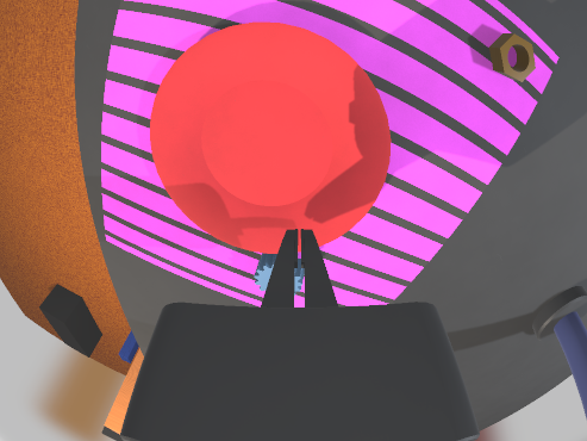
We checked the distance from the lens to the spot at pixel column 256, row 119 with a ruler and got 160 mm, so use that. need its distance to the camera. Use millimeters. 160 mm
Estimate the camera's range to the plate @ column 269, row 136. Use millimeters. 165 mm
